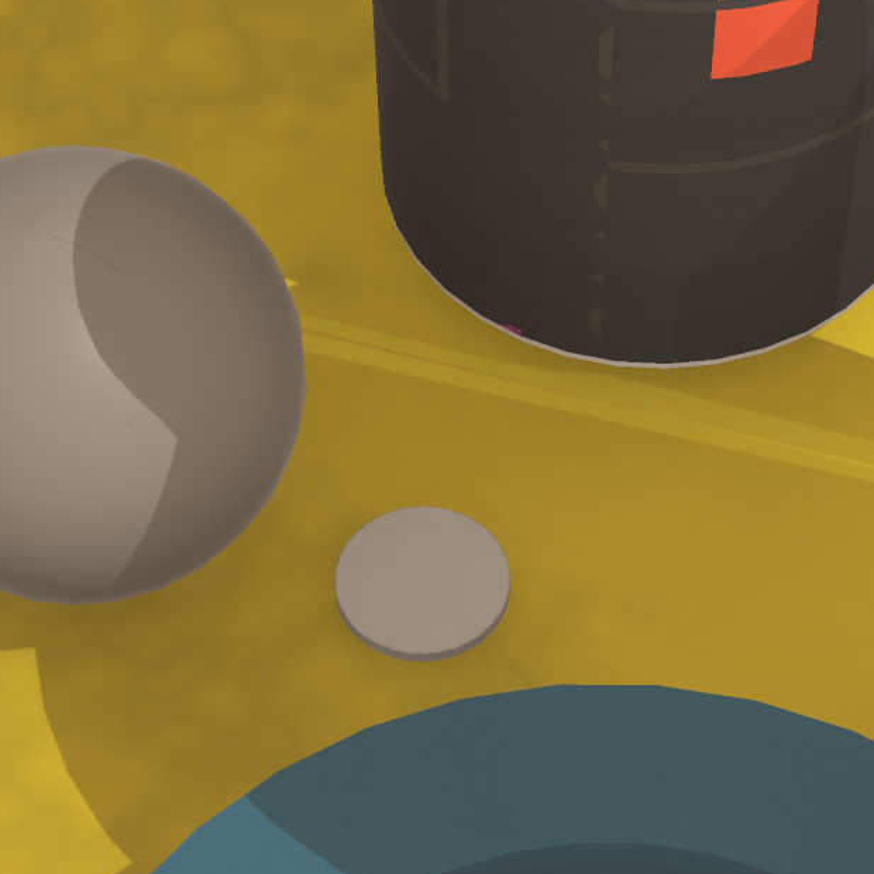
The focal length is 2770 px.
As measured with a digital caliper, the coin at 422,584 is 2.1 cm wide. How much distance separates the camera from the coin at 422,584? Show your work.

True span: about 2.1 cm (your figure)
Edges: (334, 583), (509, 583)
Span in the image = 509 - 334 = 175 px
Distance = focal length * true span / span in the image = 2770 * 2.1 / 175 = 33.2 cm
